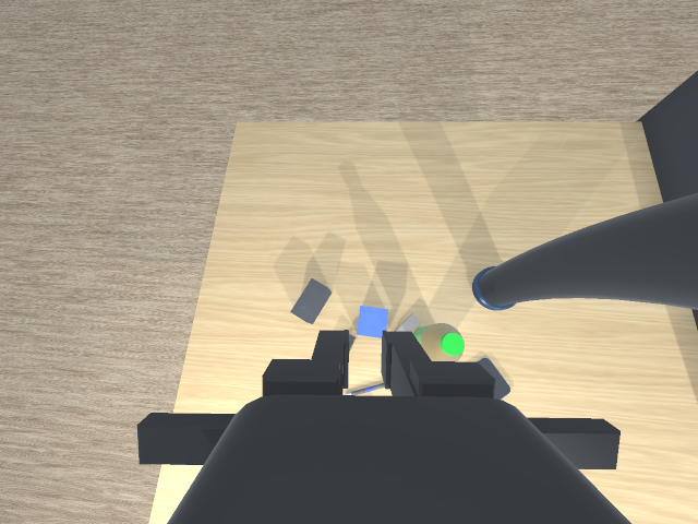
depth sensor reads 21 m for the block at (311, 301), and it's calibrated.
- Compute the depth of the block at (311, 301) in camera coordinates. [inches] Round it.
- Roughly 21 in. The 21 m figure must have the wrong number or unit.
